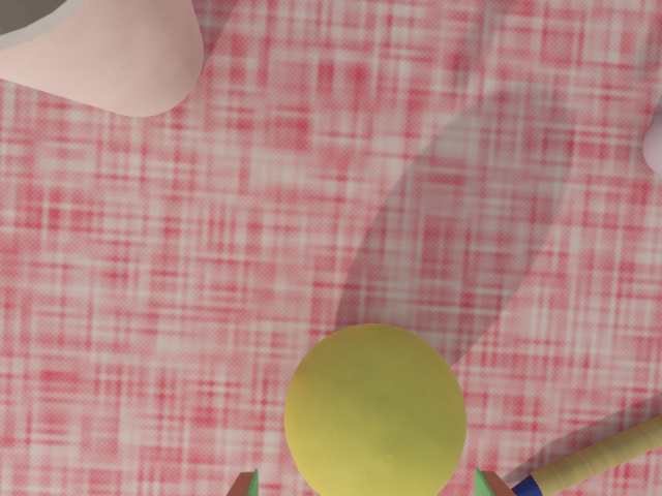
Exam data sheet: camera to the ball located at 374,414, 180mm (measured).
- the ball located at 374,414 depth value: 180mm.
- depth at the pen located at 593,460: 259mm.
